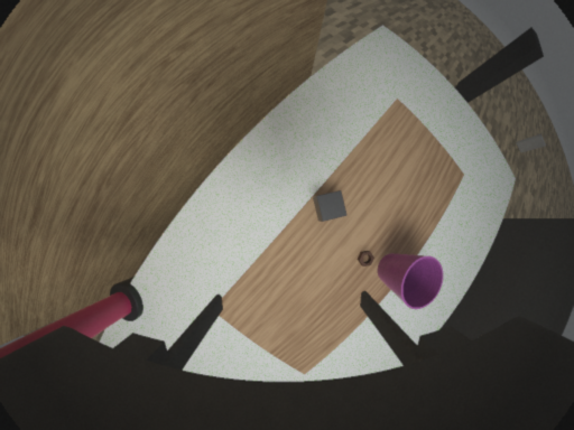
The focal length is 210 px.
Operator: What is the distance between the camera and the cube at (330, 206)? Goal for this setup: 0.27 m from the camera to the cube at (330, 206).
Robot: 0.326 m.
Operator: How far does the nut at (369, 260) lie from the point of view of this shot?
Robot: 0.361 m.
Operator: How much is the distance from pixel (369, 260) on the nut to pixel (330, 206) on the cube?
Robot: 0.131 m.
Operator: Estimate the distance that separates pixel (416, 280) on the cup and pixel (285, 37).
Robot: 0.699 m.
